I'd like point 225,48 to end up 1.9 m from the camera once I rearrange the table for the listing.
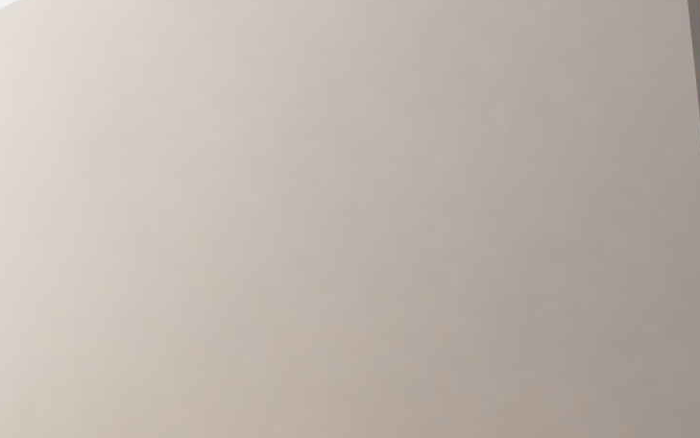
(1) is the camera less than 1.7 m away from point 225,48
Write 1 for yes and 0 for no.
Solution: 1
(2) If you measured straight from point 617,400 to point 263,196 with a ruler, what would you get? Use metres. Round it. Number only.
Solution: 0.2
